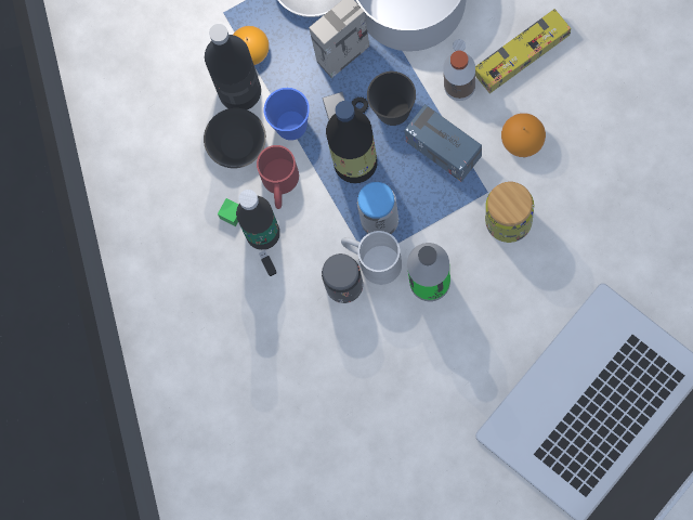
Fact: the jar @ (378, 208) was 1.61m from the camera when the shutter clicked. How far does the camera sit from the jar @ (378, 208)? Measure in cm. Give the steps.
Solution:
Distance = 161.0 cm (your figure)
Answer: 161.0 cm
